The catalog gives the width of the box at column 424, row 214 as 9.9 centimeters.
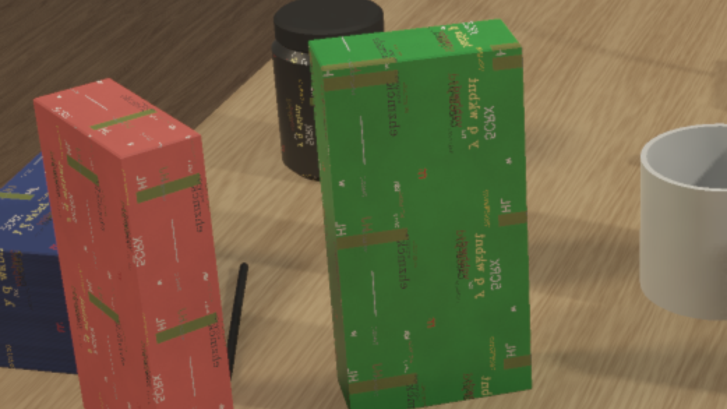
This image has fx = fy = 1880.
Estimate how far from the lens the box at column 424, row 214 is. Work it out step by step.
Actual span = 9.9 cm (from the question)
Endpoints: (324, 227), (527, 209)
Apparent span = √((527 − 324)² + (227 − 209)²) = 204 px
Distance = focal length × actual span ÷ apparent span = 1880 × 9.9 ÷ 204 = 91.2 cm
